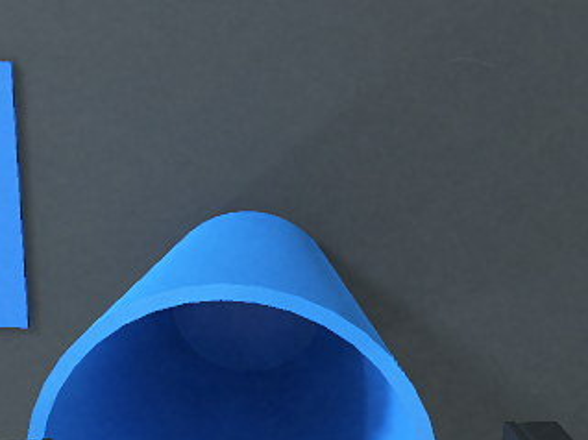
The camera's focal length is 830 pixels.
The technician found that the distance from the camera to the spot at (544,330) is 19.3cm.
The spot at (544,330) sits 19.3cm from the camera.
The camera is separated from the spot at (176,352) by 18.1cm.
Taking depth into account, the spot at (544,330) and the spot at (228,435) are 7.6cm apart.
